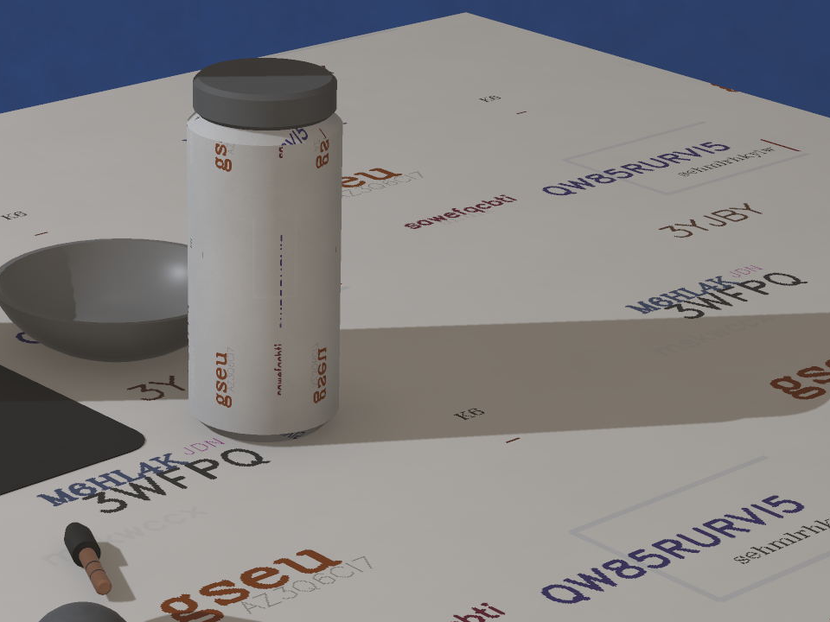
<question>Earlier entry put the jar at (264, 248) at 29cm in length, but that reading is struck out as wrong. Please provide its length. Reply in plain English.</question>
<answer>It's 16cm long.</answer>
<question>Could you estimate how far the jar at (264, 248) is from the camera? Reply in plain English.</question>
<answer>The camera is 114.2cm from the jar at (264, 248).</answer>
